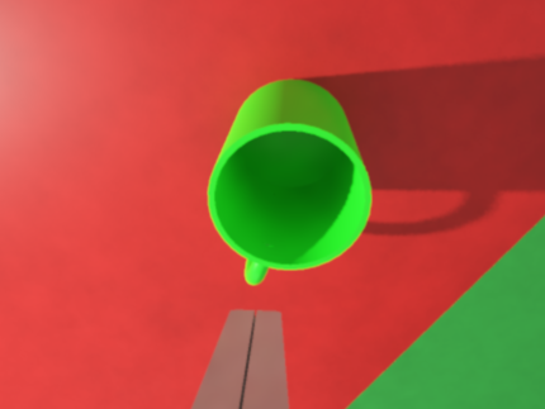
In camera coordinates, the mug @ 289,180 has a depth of 30.6 cm.
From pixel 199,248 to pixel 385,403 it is 127.4 cm.
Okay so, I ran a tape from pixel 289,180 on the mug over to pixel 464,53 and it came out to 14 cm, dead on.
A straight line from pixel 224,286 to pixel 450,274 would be 18.2 cm long.
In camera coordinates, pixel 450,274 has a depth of 35.1 cm.
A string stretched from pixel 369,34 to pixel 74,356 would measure 37.3 cm.
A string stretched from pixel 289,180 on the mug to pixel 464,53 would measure 14 cm.
